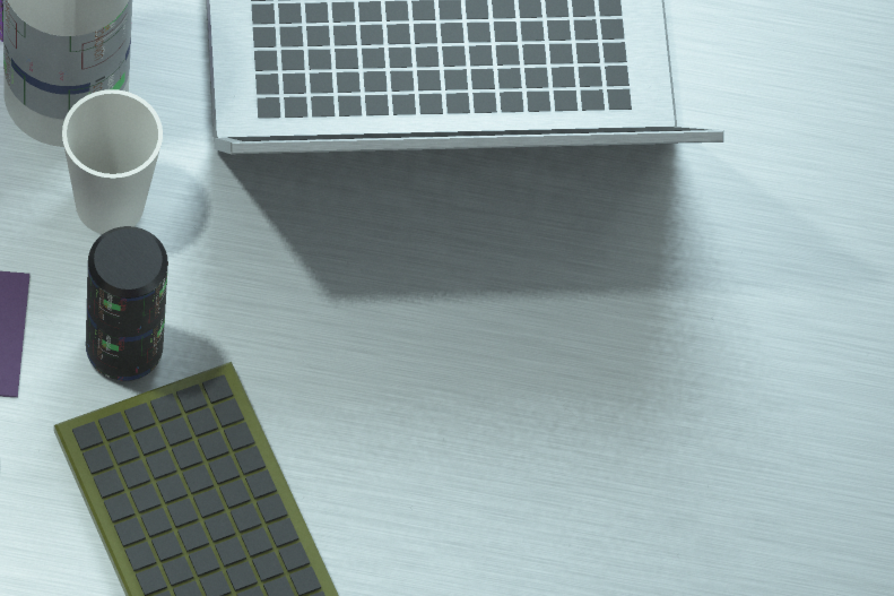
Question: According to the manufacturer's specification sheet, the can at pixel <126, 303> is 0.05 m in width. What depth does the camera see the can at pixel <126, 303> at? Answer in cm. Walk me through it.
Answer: Real span = 5.0 cm (from the question)
Edges: (87, 302), (165, 304)
Apparent span = sqrt((165 - 87)**2 + (304 - 302)**2) = 78 px
Focal length ~ 4720 px
Distance = focal length * real span / apparent span = 4720 * 5.0 / 78 = 302.6 cm
